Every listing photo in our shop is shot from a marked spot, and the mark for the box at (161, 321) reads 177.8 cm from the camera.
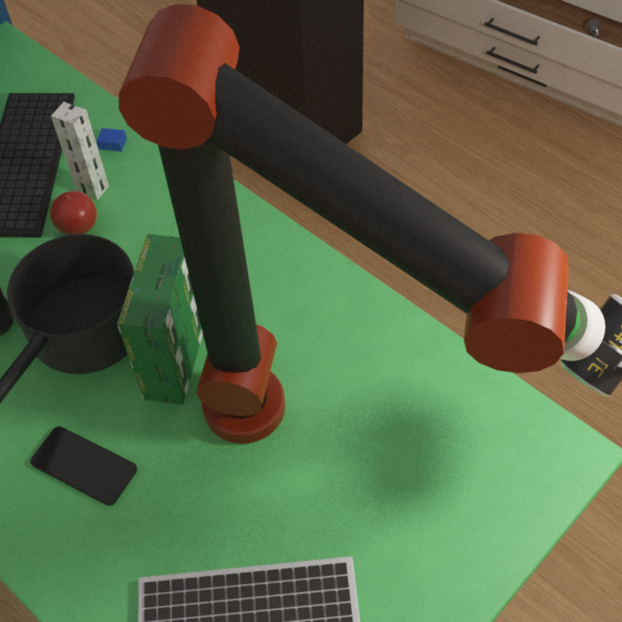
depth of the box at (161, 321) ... 177.8 cm.
